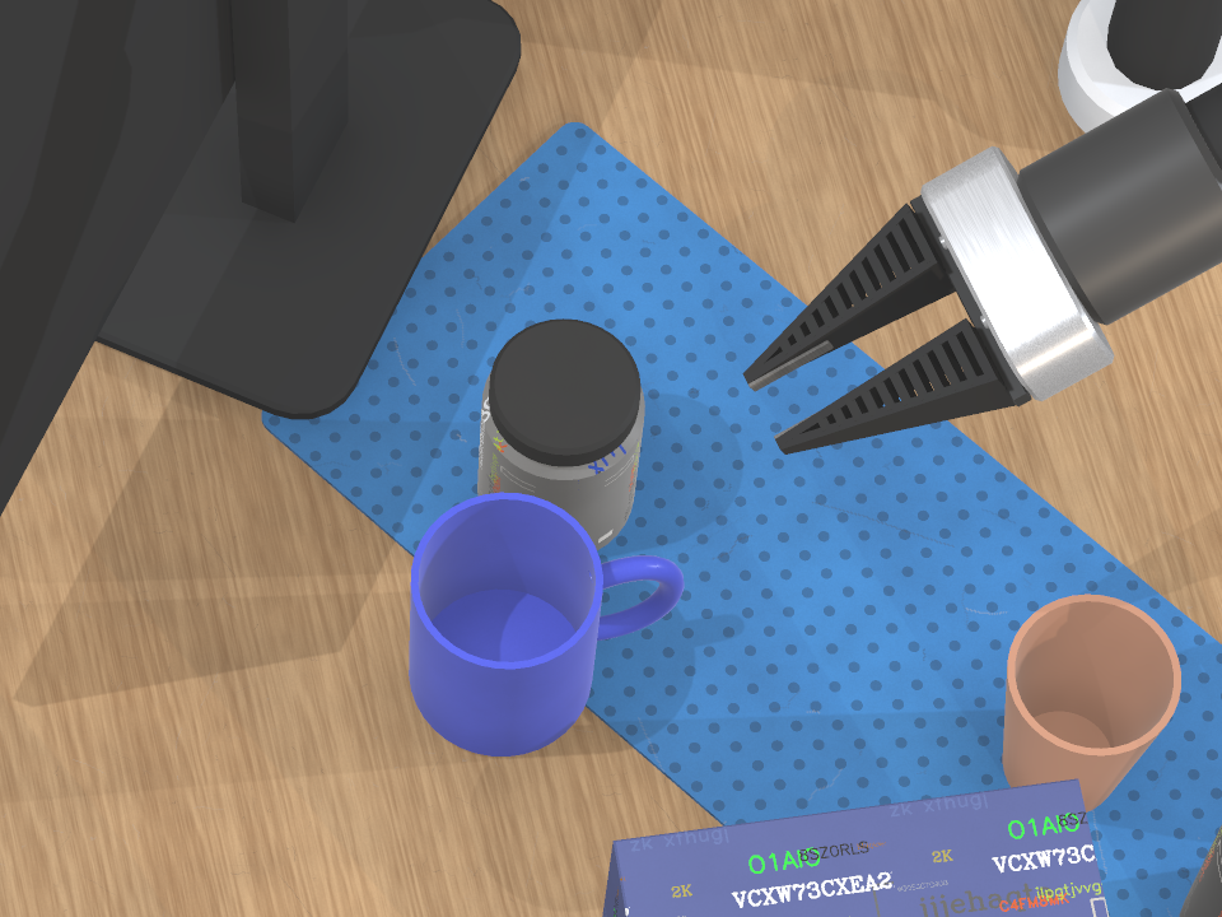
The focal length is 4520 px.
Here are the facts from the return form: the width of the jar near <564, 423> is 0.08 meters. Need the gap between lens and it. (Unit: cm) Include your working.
Real size = 8.0 cm (as stated)
Endpoints: (481, 421), (641, 441)
Apparent size = √((641 − 481)² + (441 − 421)²) = 161 px
Depth = focal length × real size ÷ apparent size = 4520 × 8.0 ÷ 161 = 224.6 cm
